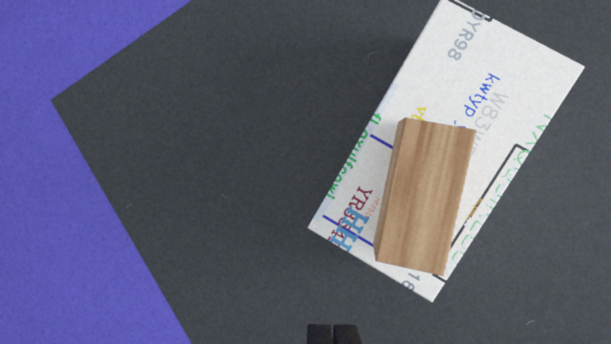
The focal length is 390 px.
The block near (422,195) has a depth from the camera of 15.3cm.
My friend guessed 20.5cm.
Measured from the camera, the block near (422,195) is 15.3cm away.
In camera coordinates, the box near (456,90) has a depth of 17.6cm.
